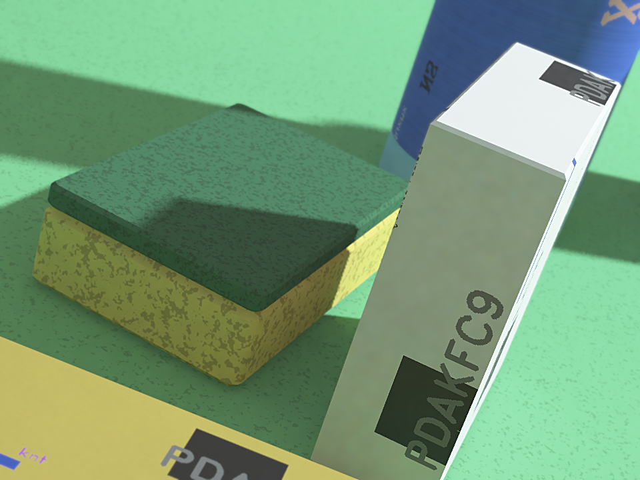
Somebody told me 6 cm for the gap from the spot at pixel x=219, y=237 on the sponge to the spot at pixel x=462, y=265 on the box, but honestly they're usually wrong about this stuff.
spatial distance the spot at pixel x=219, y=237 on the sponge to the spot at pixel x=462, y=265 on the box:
7 cm
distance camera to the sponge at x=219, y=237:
28 cm
